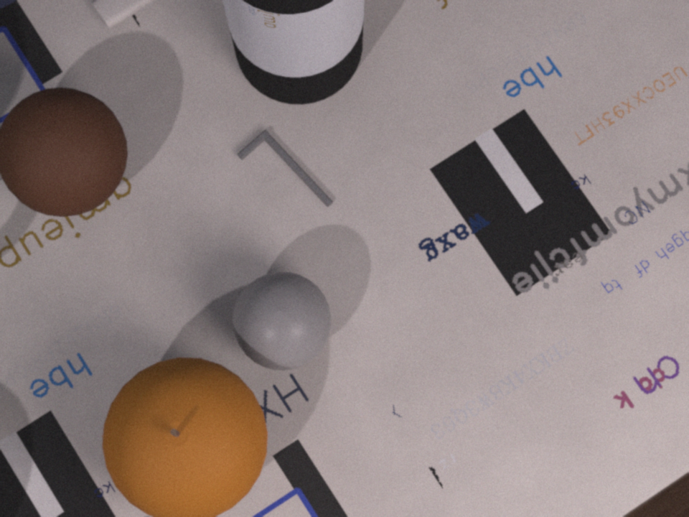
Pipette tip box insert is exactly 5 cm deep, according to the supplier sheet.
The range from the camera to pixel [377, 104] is 66 cm.
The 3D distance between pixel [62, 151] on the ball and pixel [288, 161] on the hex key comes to 11 cm.
